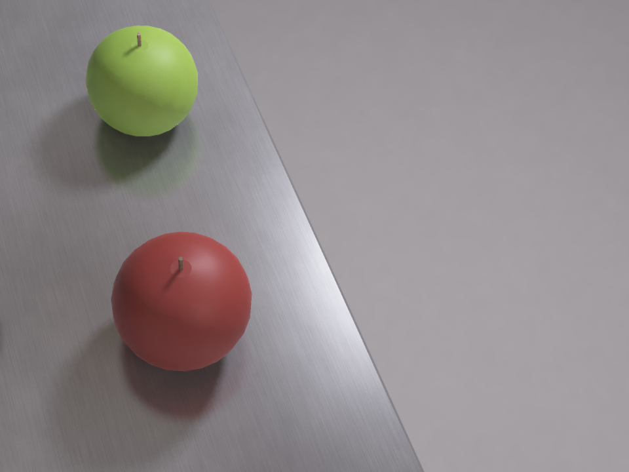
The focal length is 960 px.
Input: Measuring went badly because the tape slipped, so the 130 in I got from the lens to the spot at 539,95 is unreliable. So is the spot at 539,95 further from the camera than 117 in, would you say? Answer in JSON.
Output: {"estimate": false}
